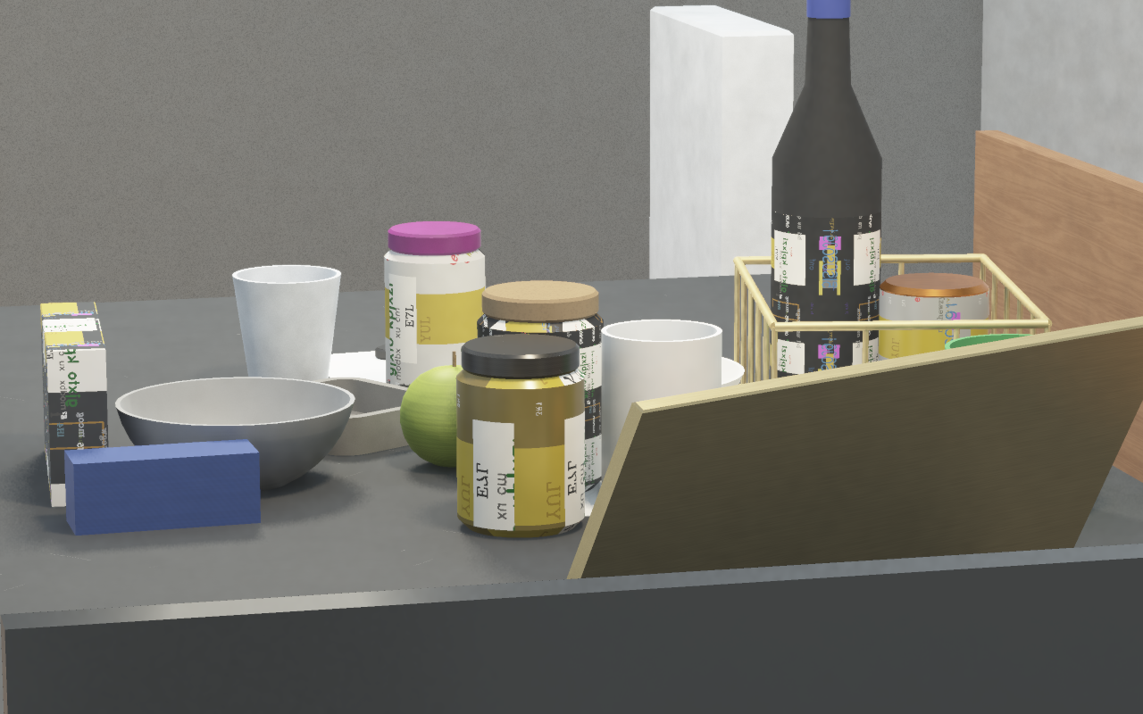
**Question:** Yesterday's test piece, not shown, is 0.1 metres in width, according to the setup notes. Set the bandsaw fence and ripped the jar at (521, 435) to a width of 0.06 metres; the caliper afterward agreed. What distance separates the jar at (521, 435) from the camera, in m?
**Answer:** 1.64 metres.

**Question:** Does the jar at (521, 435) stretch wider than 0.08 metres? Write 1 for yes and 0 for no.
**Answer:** 0

